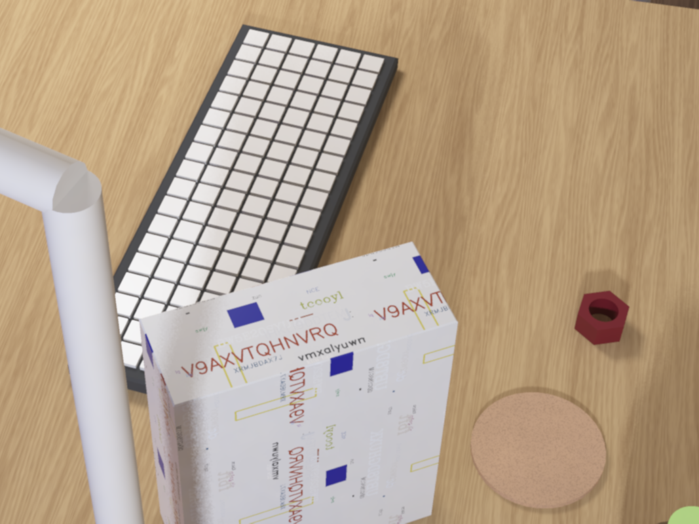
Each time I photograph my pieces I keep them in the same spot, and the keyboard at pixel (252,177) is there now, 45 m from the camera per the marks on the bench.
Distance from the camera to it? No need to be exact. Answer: That 45 m doesn't fit this picture. I'd estimate 45 inches.
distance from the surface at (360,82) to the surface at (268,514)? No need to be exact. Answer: 17 inches
